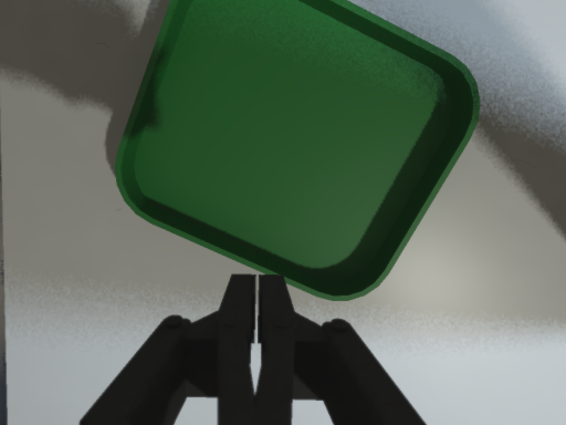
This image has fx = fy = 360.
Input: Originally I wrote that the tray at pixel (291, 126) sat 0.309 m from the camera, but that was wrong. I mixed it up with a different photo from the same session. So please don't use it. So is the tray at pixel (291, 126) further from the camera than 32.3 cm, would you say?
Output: No.
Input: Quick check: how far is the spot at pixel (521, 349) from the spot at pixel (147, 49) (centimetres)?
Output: 36
